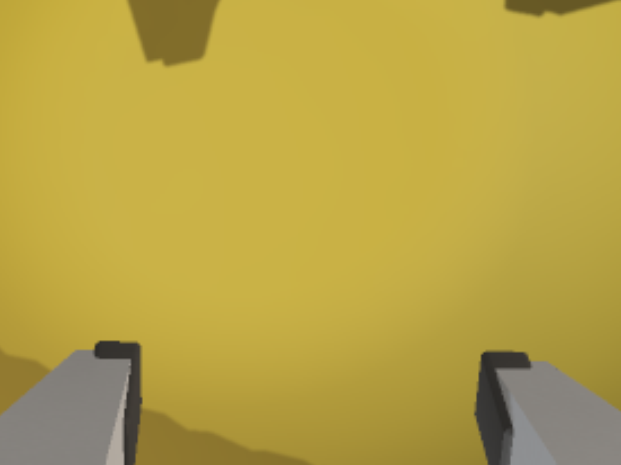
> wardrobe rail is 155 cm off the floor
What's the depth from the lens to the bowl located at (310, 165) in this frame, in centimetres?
19
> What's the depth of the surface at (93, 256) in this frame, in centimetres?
19
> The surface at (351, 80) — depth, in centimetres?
19
